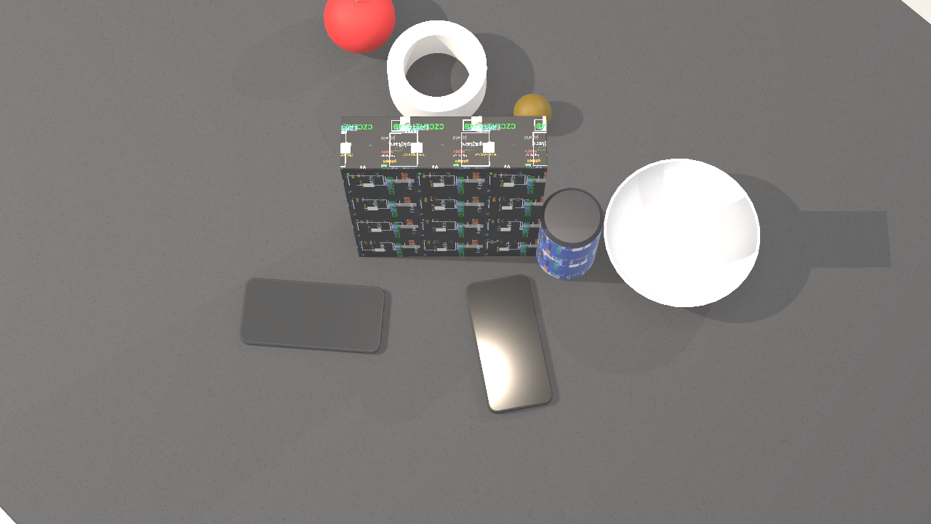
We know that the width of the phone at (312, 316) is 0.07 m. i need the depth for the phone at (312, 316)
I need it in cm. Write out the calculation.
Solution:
Physical span ~ 7.0 cm, as given
Endpoints: (309, 348), (314, 282)
Span in pixels = sqrt((314 - 309)**2 + (348 - 282)**2) = 66 px
Focal length ~ 1580 px
Depth = focal length * physical span / span in pixels = 1580 * 7.0 / 66 = 167.6 cm
